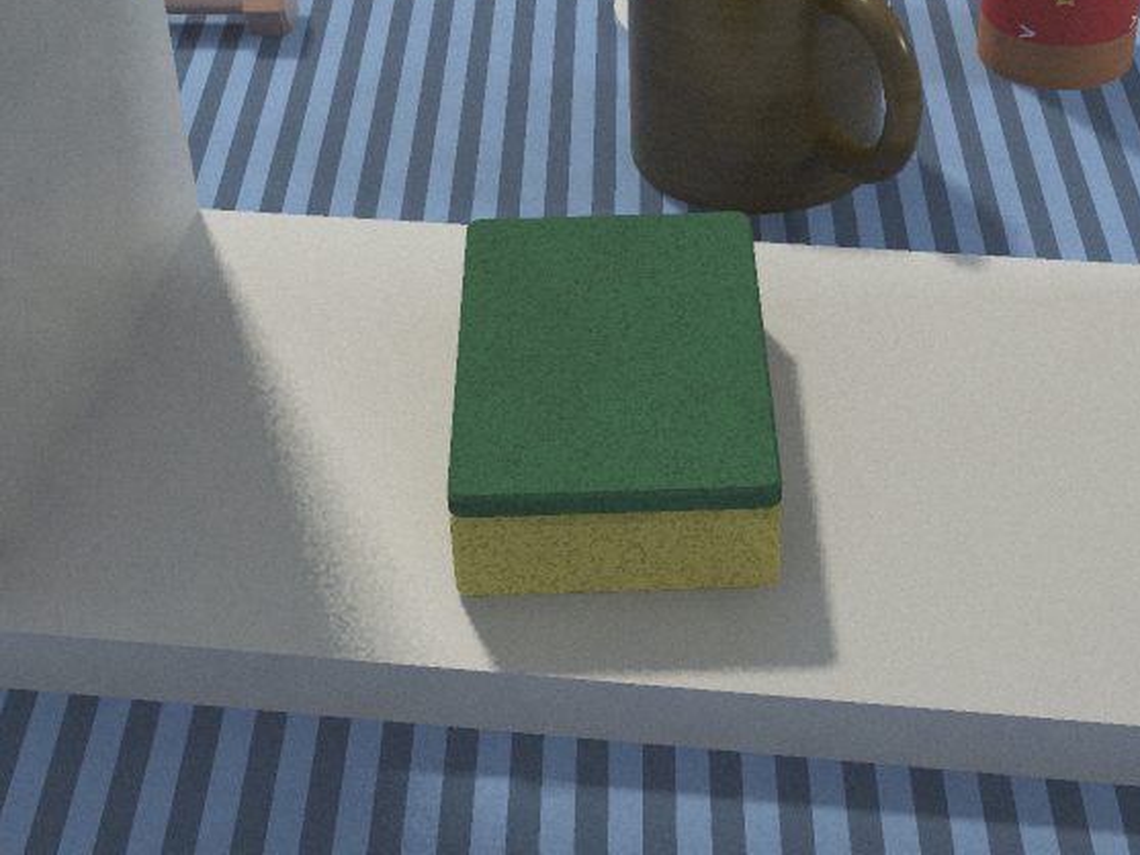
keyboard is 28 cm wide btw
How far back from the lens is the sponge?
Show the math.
Physical size ≈ 6.7 cm
Edges: (452, 408), (769, 398)
Size in the image = √((769 − 452)² + (408 − 398)²) = 317 px
Focal length ≈ 2140 px
Distance = focal length × physical size / size in the image = 2140 × 6.7 / 317 = 45.2 cm
